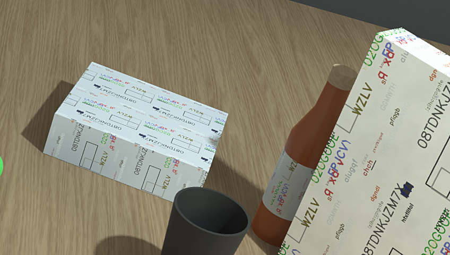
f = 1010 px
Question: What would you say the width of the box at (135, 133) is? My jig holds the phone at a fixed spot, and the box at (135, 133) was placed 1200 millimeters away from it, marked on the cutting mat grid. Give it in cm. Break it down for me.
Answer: Distance = 120.0 cm, as given
Opposite edges: (61, 105), (211, 161)
Span in pixels = √((211 − 61)² + (161 − 105)²) = 160 px
Physical span = distance × span in pixels / focal length = 120.0 × 160 / 1010 = 19.0 cm
